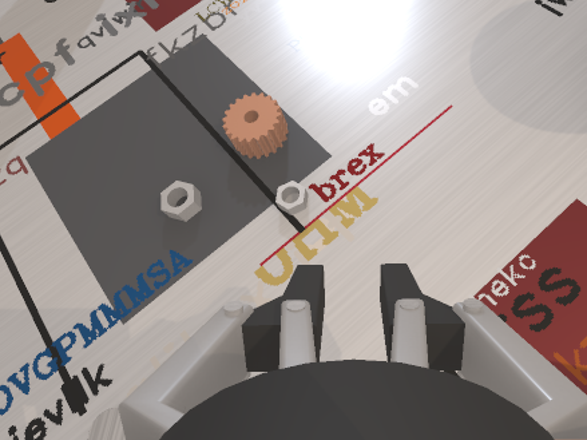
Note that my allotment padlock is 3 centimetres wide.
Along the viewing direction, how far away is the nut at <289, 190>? 20.9 centimetres.
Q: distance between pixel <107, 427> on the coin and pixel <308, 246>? 10.6 centimetres.
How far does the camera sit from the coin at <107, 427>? 18.7 centimetres.
